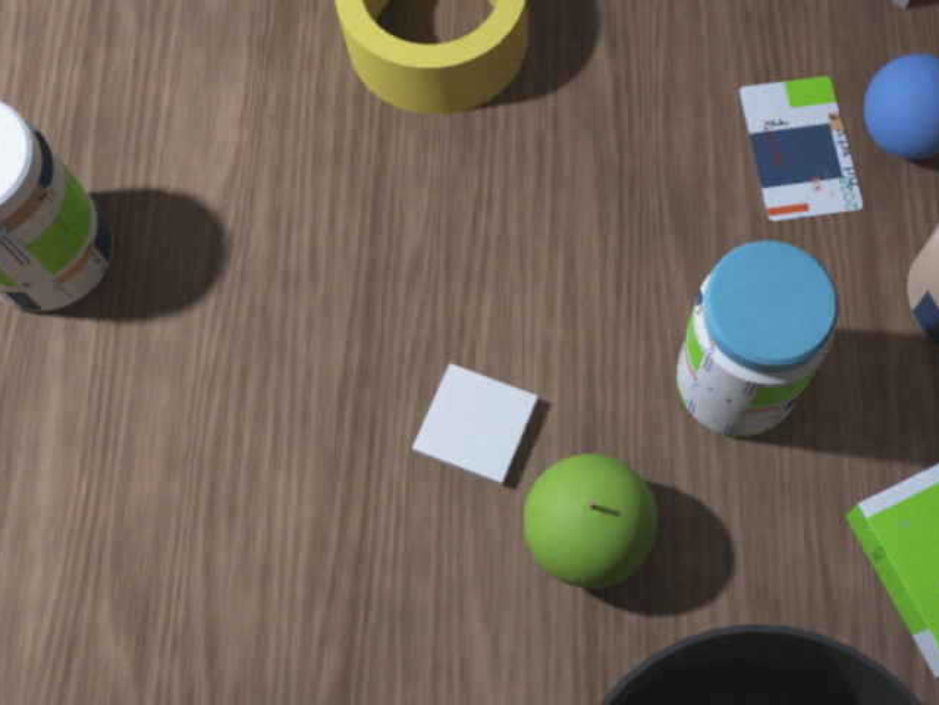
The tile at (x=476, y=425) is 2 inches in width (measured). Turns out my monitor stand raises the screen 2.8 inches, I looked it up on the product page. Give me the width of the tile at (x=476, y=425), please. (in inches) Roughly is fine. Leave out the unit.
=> 2
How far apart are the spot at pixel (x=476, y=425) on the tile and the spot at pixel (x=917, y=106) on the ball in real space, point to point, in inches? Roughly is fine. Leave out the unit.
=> 11
